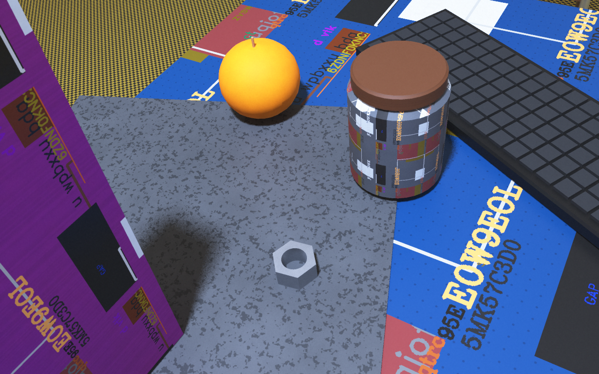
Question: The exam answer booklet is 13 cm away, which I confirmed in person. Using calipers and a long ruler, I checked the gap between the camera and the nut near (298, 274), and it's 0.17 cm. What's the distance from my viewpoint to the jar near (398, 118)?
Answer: 43.5 cm

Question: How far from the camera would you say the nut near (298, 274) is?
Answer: It looks closer to 44.2 cm, so I'd double-check that 0.17 cm.

